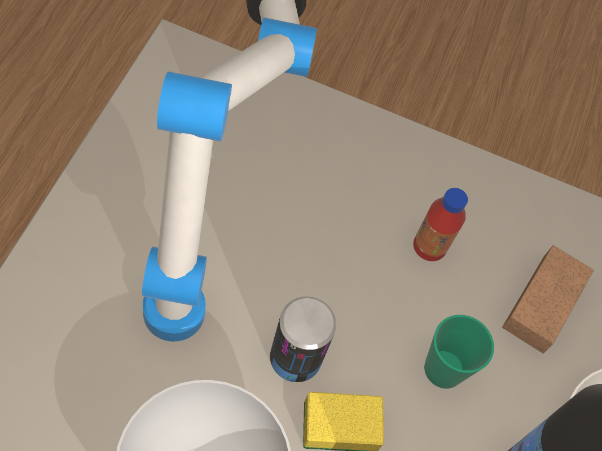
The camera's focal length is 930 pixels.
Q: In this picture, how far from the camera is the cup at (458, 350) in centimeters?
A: 119.2 centimeters.
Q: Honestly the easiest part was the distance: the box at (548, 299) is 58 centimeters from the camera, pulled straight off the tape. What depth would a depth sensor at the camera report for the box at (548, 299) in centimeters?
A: 58 centimeters.
